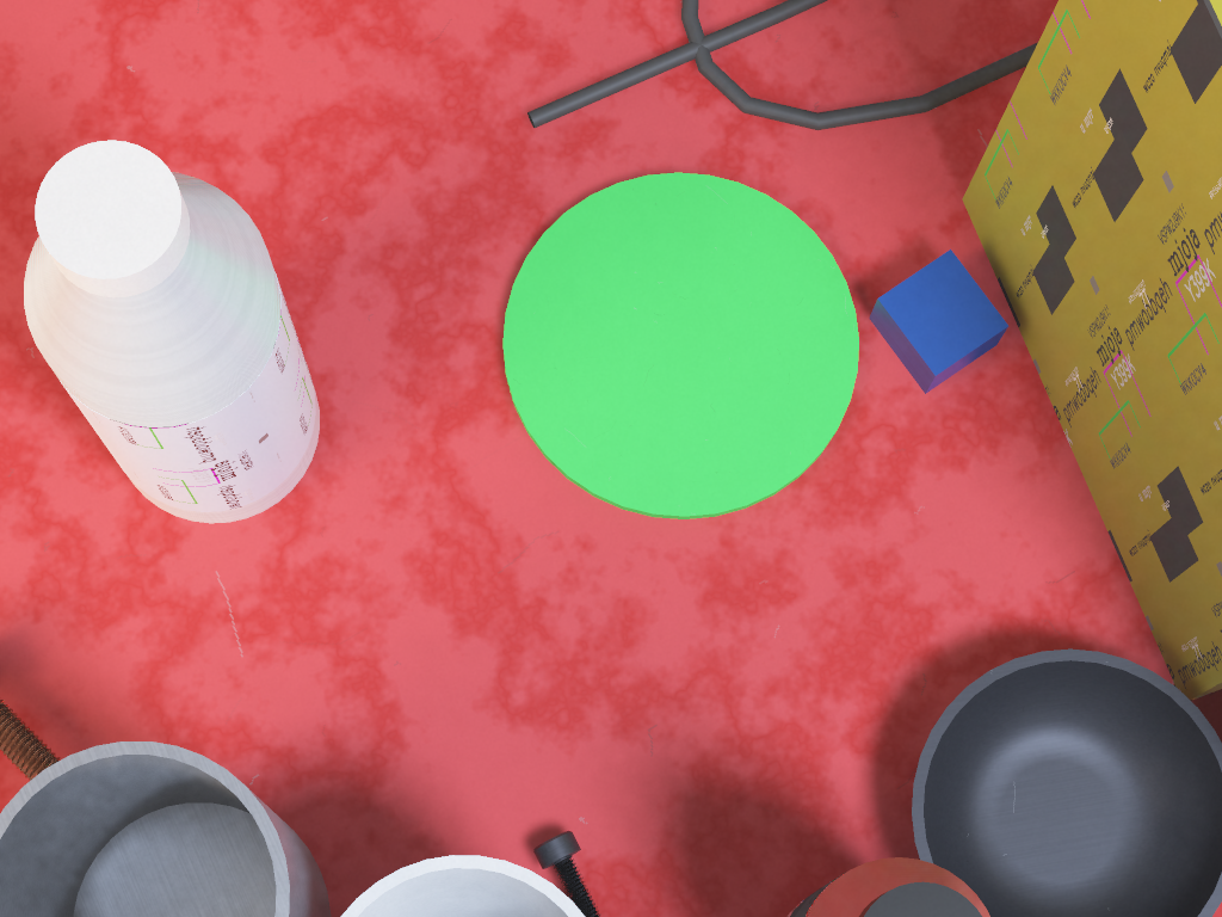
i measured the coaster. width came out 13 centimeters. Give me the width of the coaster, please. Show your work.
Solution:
Actual size = 13.0 cm (as stated)
No estimate is needed, so the answer is 13.0 cm.
